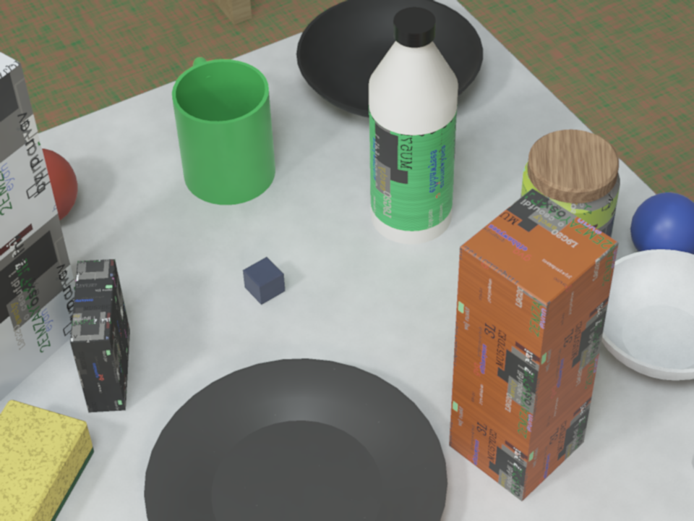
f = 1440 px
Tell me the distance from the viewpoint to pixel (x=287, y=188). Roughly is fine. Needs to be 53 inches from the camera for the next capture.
47 inches
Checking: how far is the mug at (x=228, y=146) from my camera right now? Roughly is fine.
45 inches
